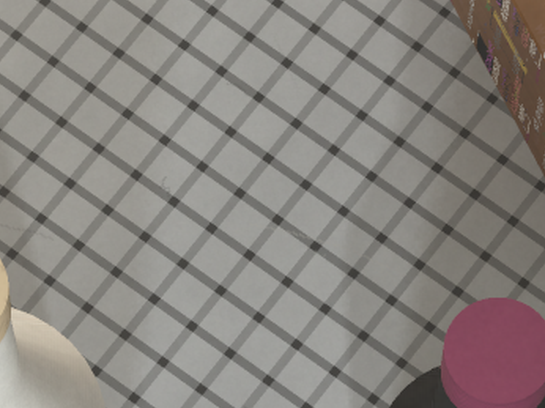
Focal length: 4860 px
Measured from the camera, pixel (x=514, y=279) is 5.1 feet away.
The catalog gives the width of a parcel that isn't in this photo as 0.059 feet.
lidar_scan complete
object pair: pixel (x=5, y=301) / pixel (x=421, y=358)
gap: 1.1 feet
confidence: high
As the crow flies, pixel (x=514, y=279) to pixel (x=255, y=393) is 0.3 feet.
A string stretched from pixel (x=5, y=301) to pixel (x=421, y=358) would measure 1.1 feet.
